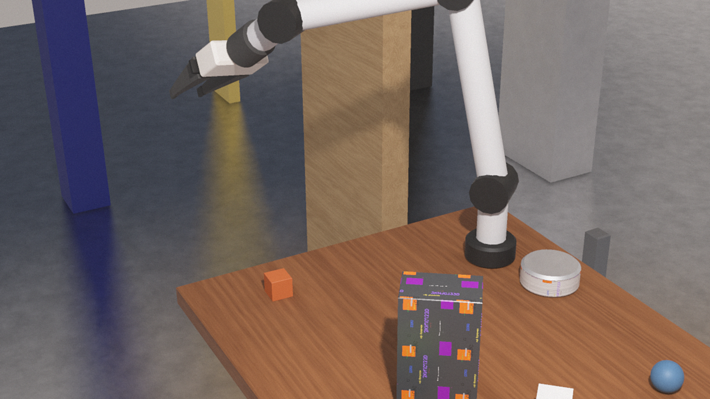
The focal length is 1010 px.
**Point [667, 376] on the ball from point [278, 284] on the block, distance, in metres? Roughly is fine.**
0.53 meters

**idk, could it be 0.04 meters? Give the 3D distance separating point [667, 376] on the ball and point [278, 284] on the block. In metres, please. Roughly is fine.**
0.53 meters

